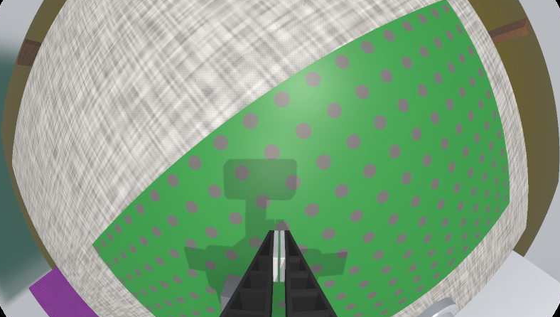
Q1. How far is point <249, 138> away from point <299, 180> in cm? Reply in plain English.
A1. Just about 4.6 cm.

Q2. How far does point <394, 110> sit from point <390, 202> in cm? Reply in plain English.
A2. Around 7.2 cm.

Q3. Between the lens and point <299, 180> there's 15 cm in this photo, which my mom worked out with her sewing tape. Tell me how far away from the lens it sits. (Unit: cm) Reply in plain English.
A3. 15 cm from the camera.

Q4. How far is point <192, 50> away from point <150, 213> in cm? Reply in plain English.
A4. I get 15.4 cm.

